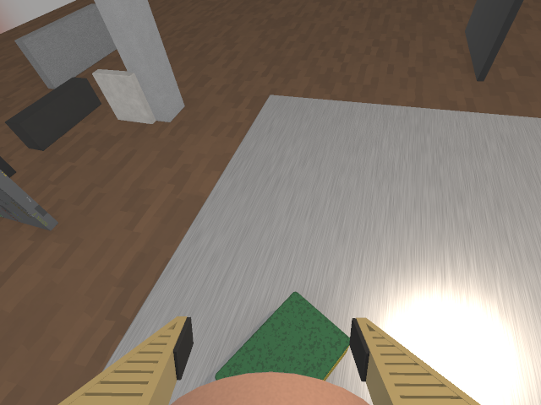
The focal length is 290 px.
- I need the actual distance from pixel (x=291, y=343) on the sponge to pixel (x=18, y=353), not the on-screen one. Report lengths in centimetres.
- around 128 cm
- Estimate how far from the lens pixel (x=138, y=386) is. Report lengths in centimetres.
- around 10.1 cm
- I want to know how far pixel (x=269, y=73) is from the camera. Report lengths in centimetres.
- around 223.1 cm
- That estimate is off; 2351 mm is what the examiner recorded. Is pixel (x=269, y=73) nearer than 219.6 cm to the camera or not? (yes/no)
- no
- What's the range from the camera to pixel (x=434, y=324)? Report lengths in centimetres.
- around 27.5 cm
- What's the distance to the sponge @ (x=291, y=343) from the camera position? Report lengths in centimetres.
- around 24.1 cm
